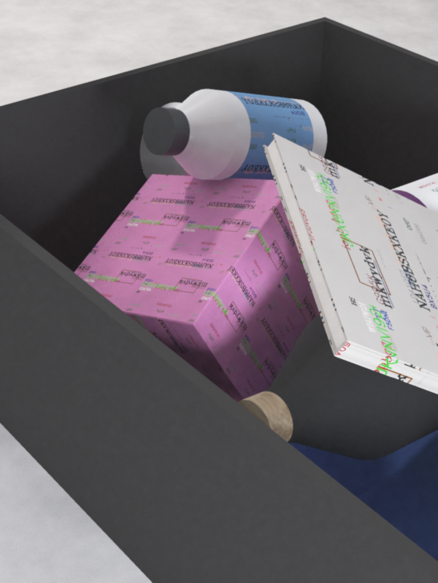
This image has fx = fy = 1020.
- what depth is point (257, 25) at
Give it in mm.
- approximately 1355 mm
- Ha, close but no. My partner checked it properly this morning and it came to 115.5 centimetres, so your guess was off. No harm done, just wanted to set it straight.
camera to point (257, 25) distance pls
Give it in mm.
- 1155 mm
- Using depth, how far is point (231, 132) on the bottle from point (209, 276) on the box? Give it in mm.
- approximately 86 mm
